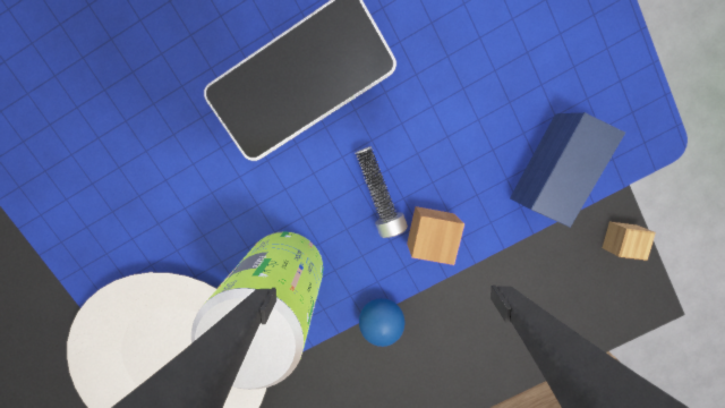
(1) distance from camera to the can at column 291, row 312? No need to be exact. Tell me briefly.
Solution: Around 22 centimeters.
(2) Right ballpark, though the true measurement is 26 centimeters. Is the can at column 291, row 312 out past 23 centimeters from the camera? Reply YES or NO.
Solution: YES
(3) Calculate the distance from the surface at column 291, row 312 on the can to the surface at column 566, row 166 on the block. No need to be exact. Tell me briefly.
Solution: It comes to 26 centimeters.
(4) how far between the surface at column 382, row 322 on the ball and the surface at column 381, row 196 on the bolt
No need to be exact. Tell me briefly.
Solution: Straight line: 12 centimeters.
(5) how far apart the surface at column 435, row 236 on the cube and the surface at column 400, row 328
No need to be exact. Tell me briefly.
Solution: It comes to 10 centimeters.
